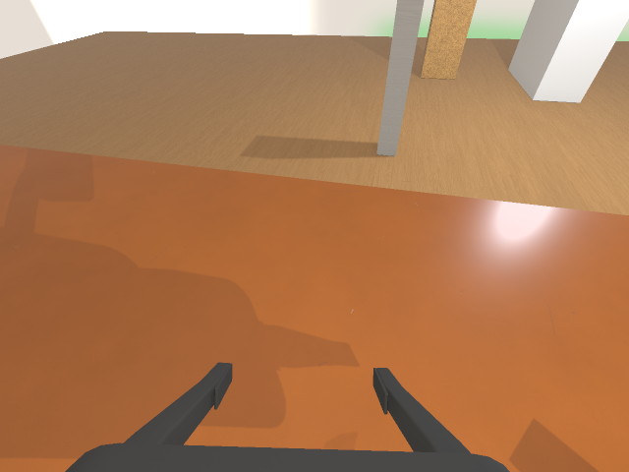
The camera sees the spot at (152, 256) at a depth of 247 millimeters.
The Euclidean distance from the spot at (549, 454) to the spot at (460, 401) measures 42 millimeters.
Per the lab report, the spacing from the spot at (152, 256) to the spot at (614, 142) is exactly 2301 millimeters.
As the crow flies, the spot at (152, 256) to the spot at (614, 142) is 2301 millimeters.
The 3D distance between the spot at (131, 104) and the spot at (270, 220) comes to 2524 millimeters.
